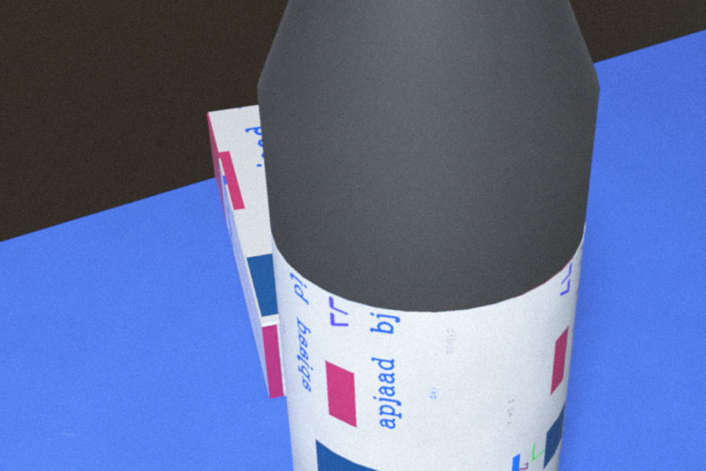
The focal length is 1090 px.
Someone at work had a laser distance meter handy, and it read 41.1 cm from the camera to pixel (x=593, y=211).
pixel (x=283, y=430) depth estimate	32.4 cm
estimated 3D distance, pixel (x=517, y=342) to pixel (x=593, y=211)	22.9 cm
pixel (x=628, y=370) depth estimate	34 cm
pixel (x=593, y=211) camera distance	41.1 cm
